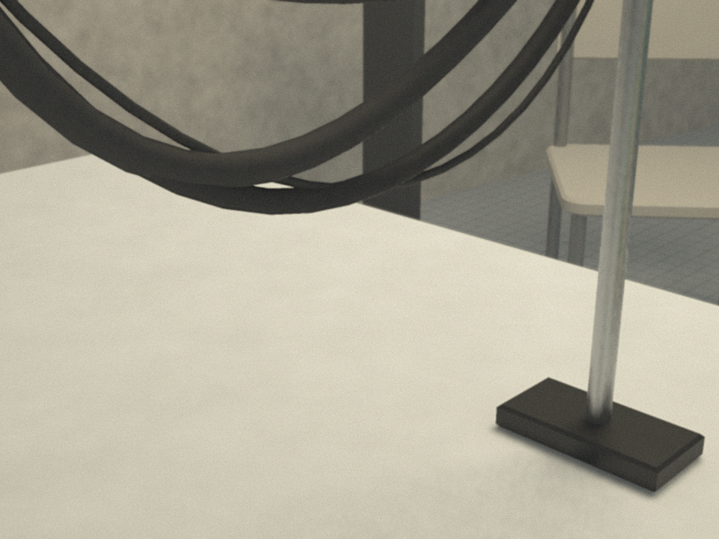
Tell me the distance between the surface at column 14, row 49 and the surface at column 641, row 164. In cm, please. roughly 188.8 cm
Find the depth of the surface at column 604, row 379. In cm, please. roughly 57.3 cm
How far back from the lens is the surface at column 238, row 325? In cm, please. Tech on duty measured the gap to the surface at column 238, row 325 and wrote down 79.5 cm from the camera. 79.5 cm
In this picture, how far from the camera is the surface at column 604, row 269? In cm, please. roughly 58.8 cm
